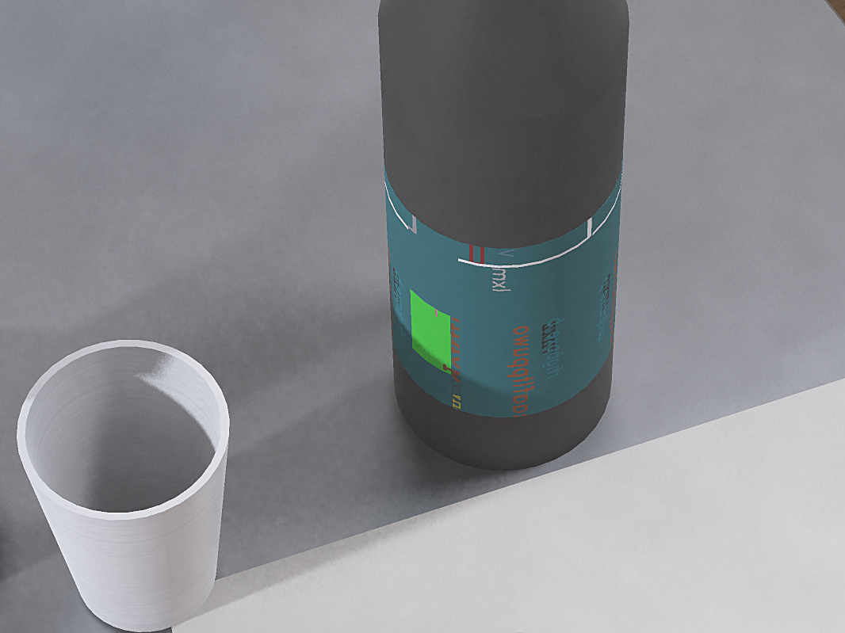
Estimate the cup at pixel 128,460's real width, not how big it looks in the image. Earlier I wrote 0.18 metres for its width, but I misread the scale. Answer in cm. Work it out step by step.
Distance ≈ 131.5 cm
Edges: (27, 475), (222, 493)
Span in the image = √((222 - 27)² + (493 - 475)²) = 196 px
Focal length ≈ 3610 px
Real span = distance × span in the image / focal length = 131.5 × 196 / 3610 = 7.1 cm
